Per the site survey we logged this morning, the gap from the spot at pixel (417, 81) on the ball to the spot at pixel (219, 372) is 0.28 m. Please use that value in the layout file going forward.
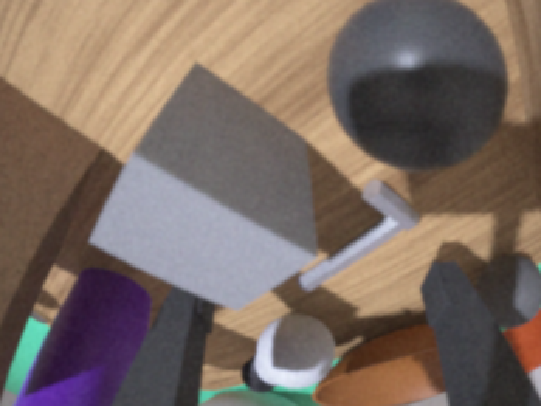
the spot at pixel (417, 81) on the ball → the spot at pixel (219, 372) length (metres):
0.28
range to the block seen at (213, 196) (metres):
0.06
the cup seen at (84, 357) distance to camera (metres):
0.12
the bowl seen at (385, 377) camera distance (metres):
0.24
